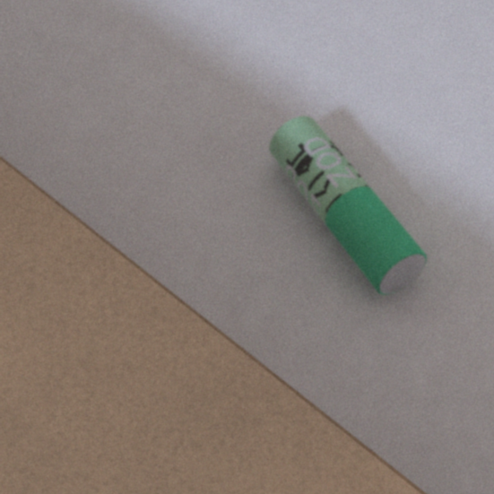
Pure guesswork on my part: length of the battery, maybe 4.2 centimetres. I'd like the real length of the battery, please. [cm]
5.1 centimetres

